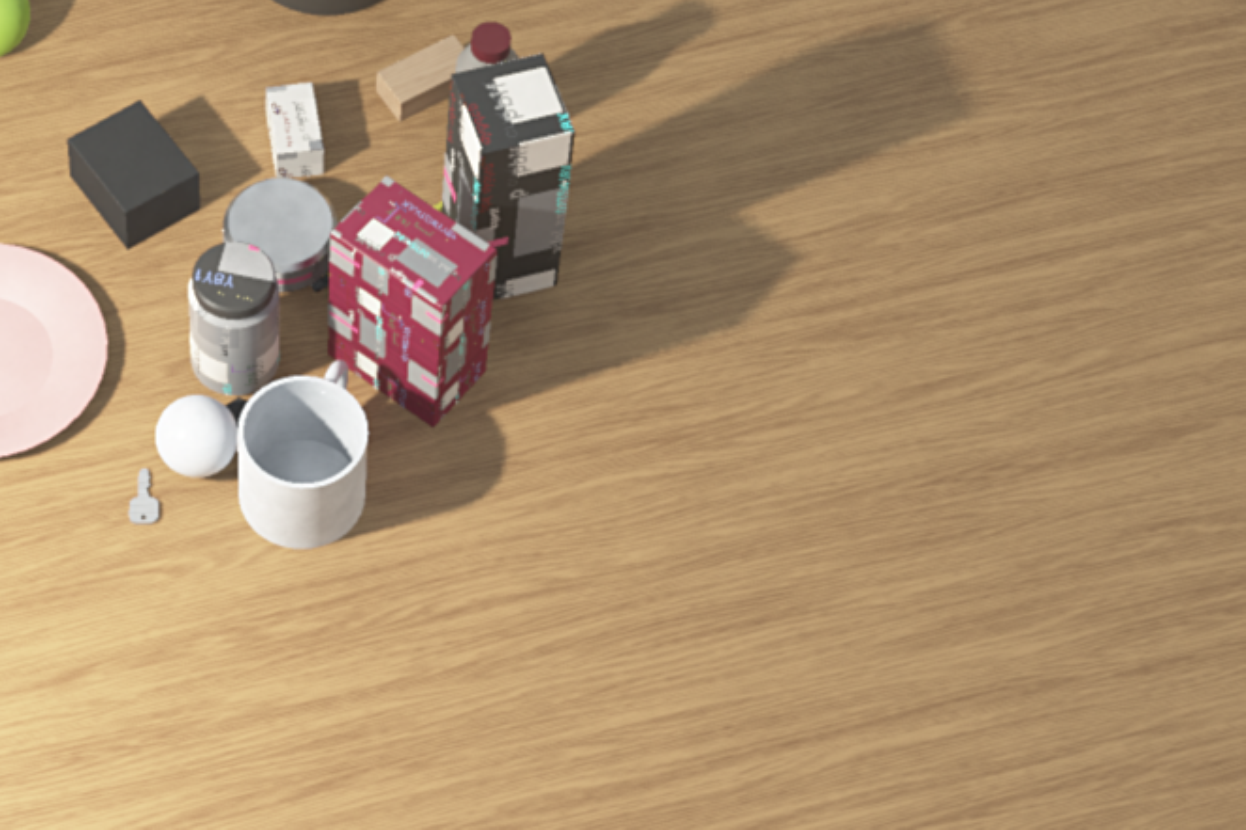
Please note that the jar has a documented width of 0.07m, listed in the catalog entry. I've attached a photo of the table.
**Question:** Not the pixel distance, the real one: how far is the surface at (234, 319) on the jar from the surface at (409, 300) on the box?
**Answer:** around 0.15m

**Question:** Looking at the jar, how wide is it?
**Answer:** 0.07m

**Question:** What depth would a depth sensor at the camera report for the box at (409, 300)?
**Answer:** around 2.88m

